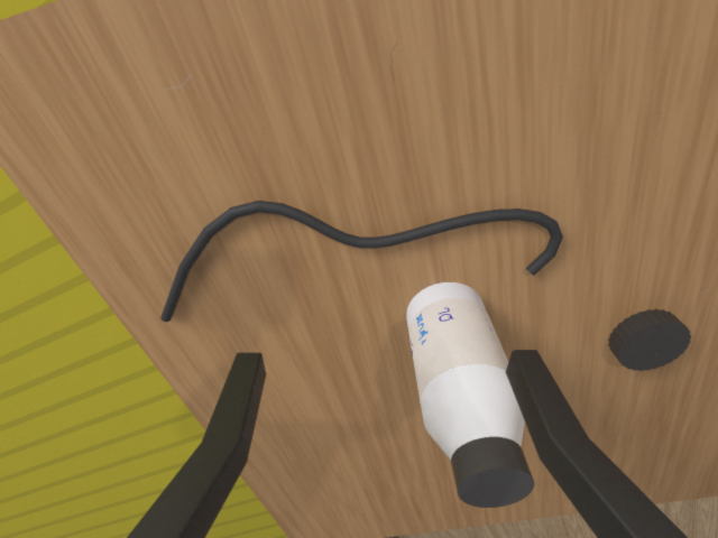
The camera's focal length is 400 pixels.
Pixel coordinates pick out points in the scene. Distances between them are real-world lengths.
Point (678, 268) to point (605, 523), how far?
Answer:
Approximately 20.1 cm
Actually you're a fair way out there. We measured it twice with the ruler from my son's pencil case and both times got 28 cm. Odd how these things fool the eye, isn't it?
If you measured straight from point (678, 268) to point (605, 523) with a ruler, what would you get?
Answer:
28 cm
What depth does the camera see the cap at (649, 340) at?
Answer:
Approximately 34 cm
